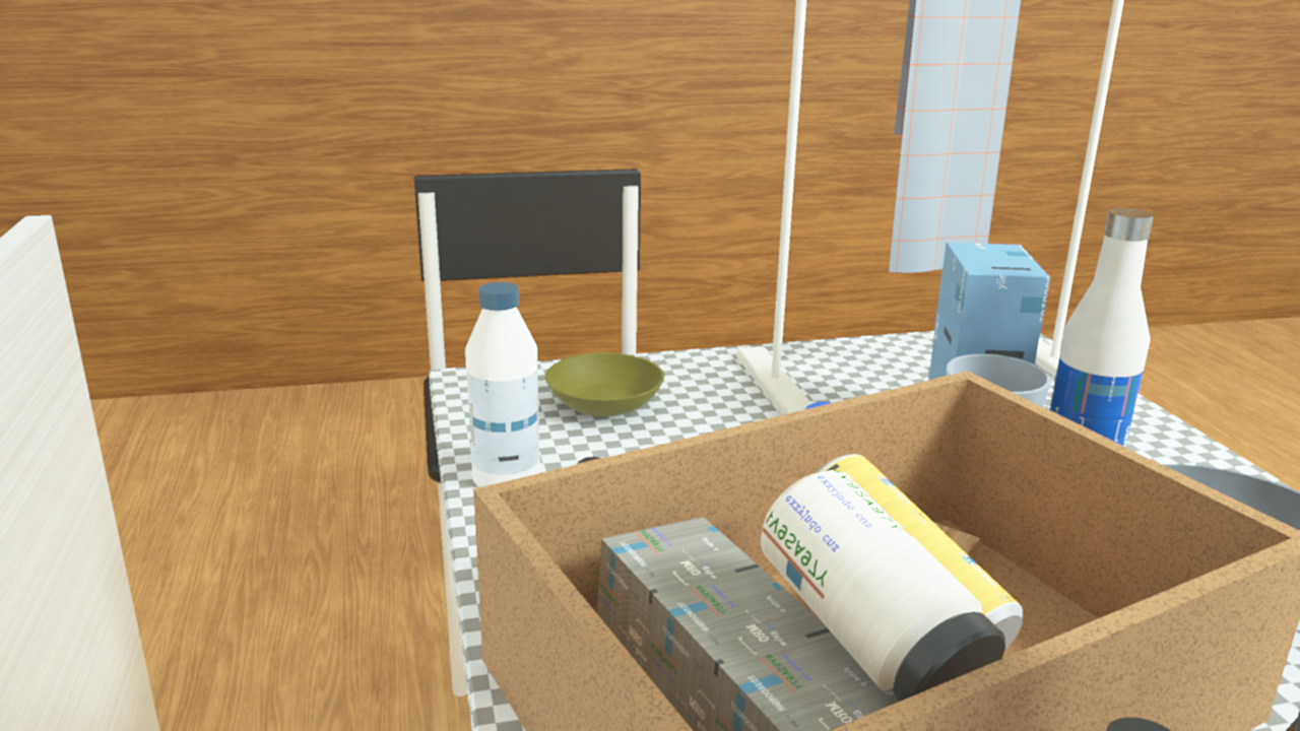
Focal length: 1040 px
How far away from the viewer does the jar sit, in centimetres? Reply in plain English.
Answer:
Close to 47.8 cm.
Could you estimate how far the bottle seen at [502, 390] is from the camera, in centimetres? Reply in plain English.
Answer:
Roughly 79.2 cm from the viewpoint.
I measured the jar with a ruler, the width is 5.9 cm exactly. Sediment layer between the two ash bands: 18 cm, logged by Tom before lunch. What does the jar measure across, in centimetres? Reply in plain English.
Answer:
Based on your figure, 5.9 cm.
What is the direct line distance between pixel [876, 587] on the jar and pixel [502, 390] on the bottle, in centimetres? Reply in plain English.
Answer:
39.2 cm
